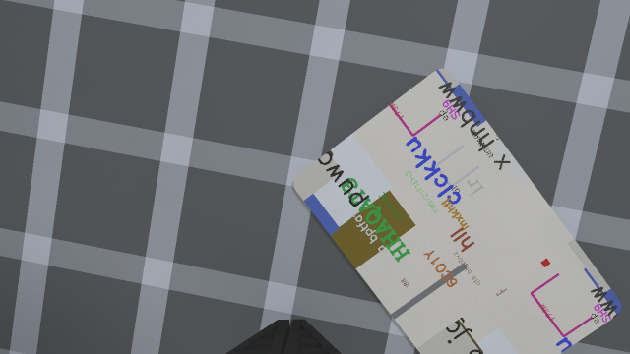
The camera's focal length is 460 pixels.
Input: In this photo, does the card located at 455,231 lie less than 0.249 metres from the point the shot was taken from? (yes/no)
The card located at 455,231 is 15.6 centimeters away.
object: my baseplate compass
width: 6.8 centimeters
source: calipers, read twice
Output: Yes.
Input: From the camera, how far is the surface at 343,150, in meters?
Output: Around 0.156 metres.
